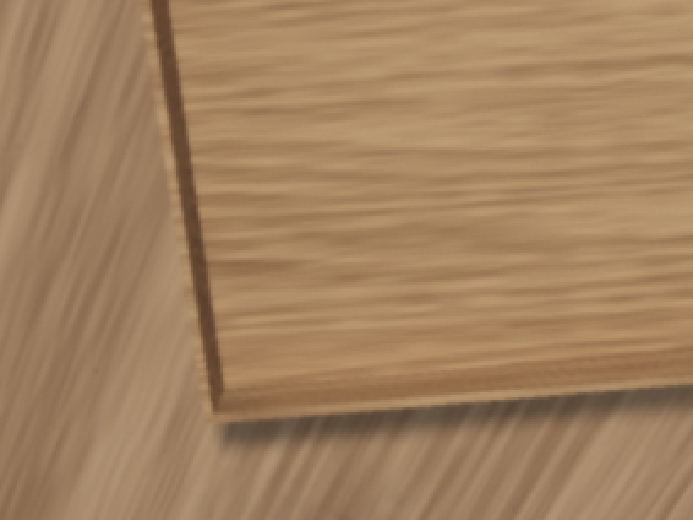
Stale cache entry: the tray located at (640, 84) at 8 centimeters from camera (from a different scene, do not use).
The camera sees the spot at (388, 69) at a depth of 19 centimeters.
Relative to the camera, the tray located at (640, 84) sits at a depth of 19 centimeters.
